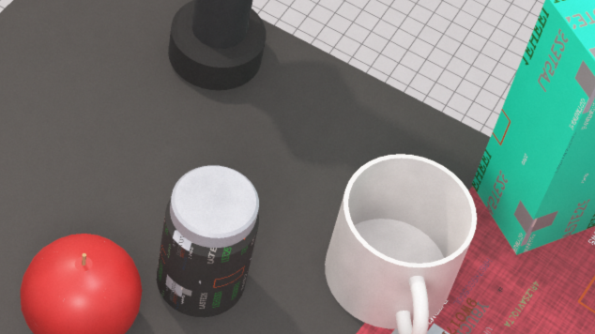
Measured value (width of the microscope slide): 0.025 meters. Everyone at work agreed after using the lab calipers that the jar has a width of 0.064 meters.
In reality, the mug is 0.097 meters wide.
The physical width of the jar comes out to 0.064 meters.
